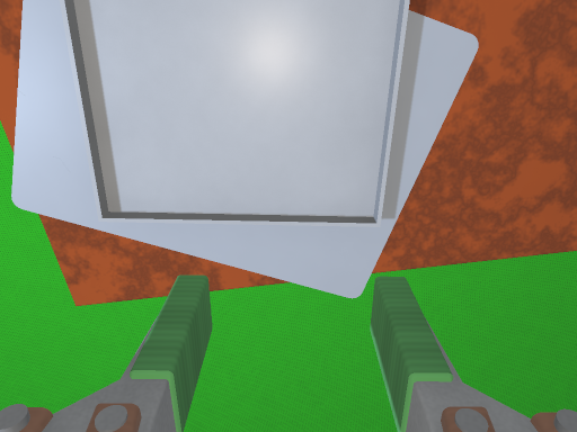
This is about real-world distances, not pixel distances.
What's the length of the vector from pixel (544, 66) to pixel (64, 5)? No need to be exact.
Around 36 cm.
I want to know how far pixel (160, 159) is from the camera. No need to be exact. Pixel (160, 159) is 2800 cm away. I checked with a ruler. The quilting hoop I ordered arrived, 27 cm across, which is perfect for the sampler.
It looks closer to 34 cm, so I'd double-check that 2800 cm.
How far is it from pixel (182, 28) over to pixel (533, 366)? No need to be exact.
Around 185 cm.
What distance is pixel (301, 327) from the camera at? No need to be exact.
Around 153 cm.
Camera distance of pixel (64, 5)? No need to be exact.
Around 28 cm.
